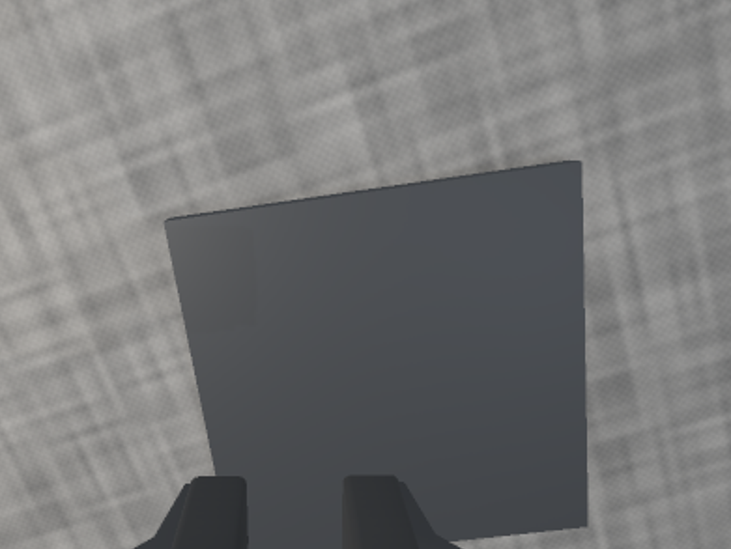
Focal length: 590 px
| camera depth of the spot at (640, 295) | 17.8 cm. |
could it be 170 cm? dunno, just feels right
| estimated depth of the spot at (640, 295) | 17.8 cm. |
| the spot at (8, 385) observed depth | 16.6 cm. |
